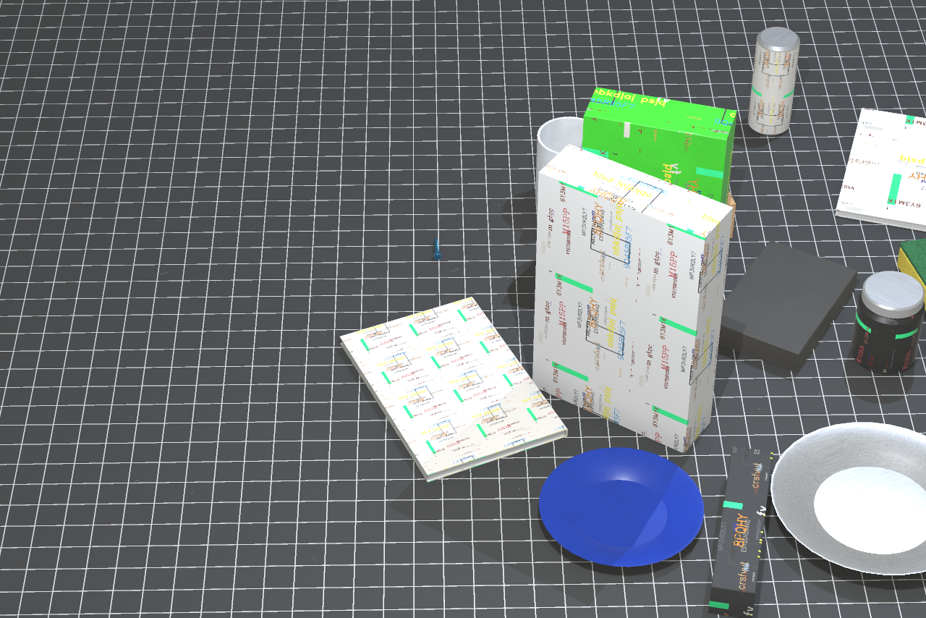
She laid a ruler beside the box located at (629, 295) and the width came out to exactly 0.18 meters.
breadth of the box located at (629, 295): 0.18 meters
